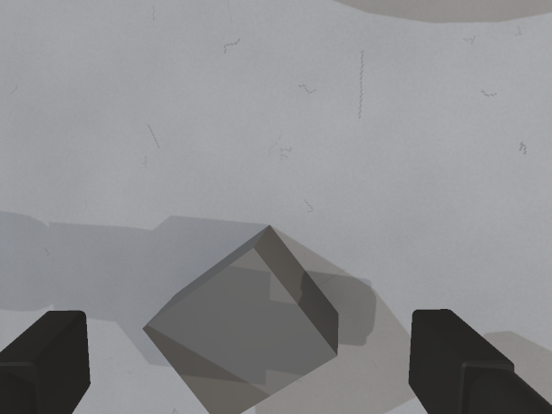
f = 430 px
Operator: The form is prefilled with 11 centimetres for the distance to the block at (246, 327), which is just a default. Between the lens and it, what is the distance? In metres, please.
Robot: approx. 0.113 m
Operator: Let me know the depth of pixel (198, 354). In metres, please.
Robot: approx. 0.116 m
